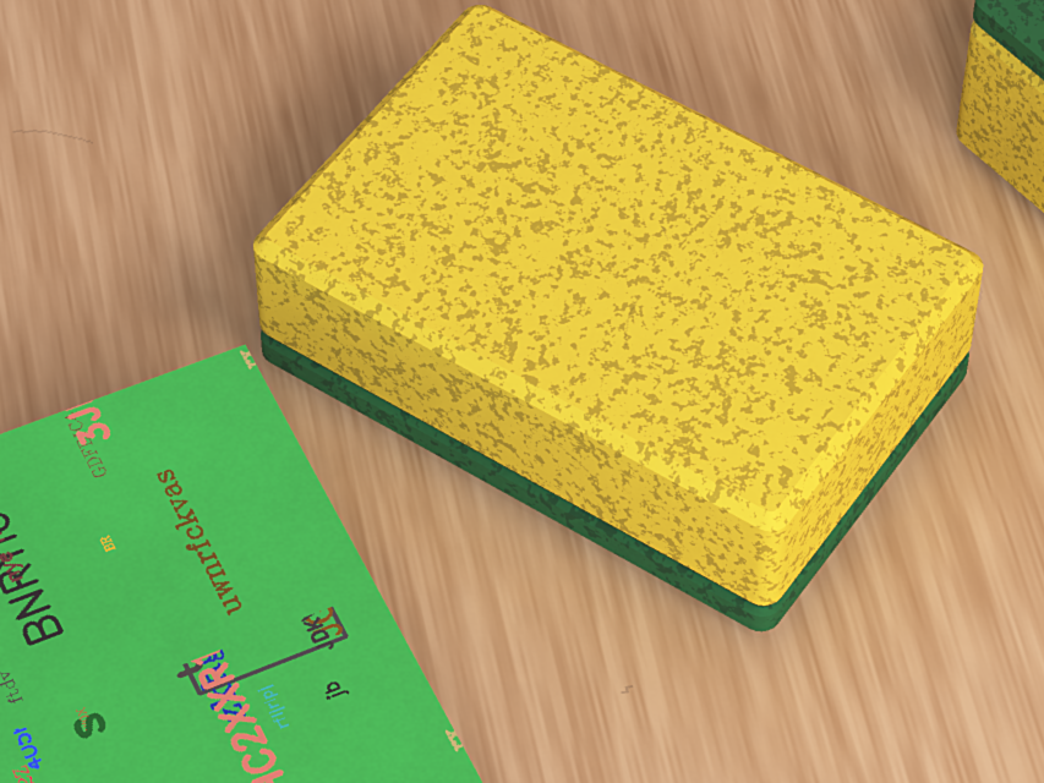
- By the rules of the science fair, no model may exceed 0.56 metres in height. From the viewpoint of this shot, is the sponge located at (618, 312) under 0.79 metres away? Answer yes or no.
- yes
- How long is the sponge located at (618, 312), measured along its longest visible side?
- 0.097 metres
